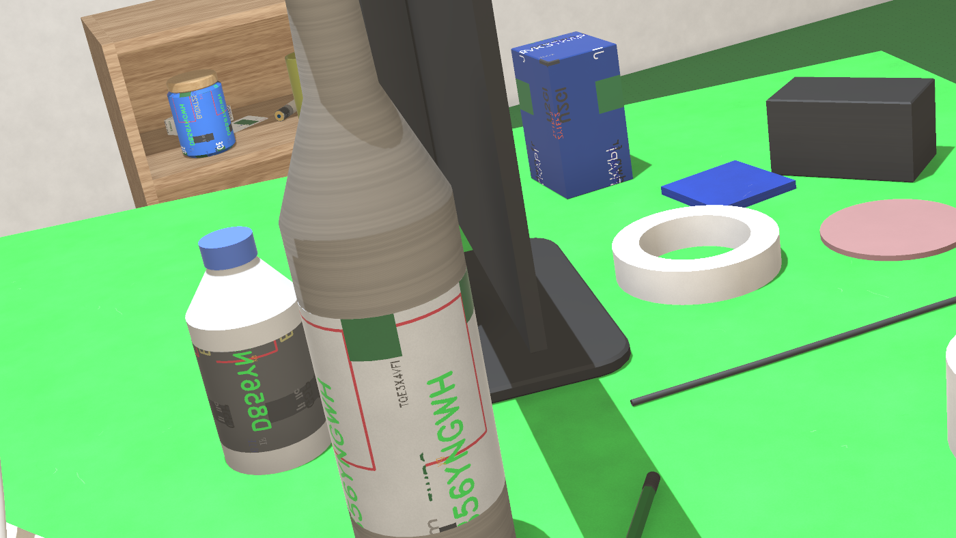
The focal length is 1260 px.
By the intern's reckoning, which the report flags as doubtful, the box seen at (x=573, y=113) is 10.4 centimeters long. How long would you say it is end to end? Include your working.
Distance from the camera: about 104.2 cm
Endpoints: (561, 35), (586, 192)
Size in the image = sqrt((586 - 561)^2 + (192 - 35)^2) = 159 px
Physical size = distance from the camera * size in the image / focal length = 104.2 * 159 / 1260 = 13.1 cm
